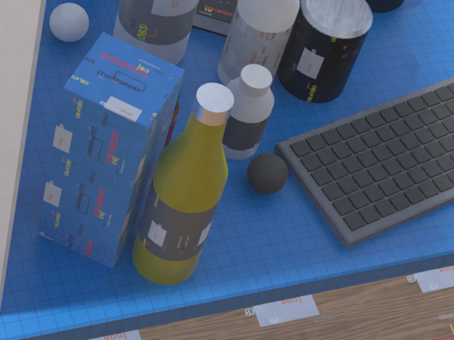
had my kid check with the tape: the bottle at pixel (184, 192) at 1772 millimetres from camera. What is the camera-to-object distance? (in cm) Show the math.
Distance from the camera: about 177.2 cm, as given
No estimate is needed, so the answer is 177.2 cm.
